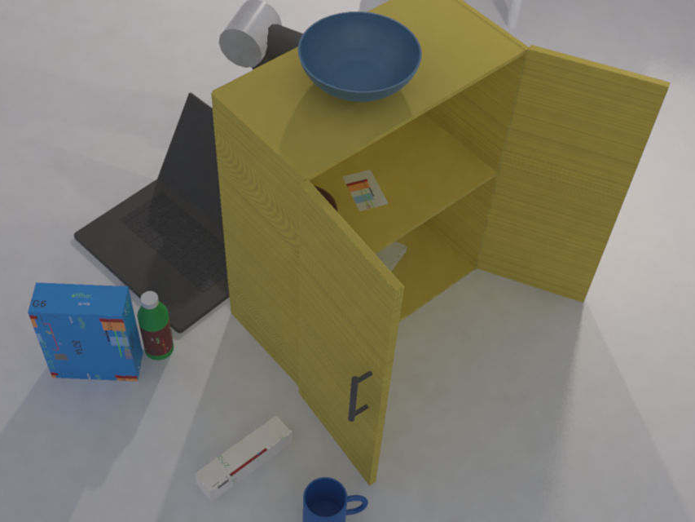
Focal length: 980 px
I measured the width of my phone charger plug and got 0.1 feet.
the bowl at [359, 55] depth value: 5 feet.
